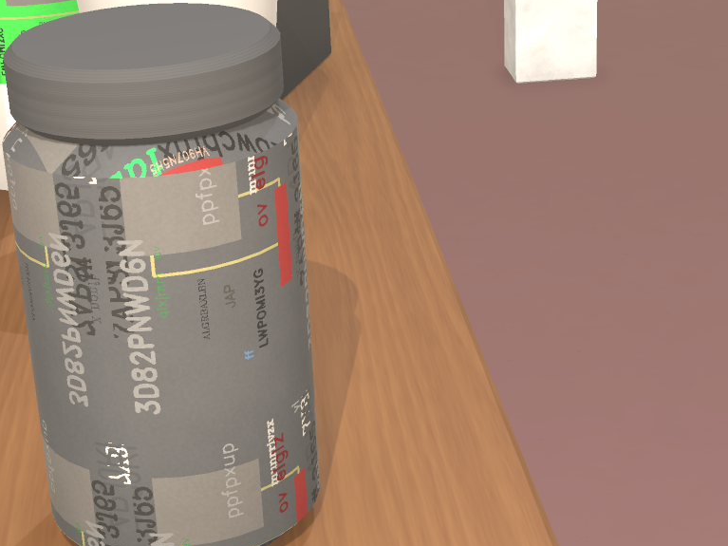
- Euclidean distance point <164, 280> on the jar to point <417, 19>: 149.7 inches
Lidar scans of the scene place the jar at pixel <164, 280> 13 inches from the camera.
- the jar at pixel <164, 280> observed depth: 13 inches
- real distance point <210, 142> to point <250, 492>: 3.2 inches
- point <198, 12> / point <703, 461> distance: 71.5 inches
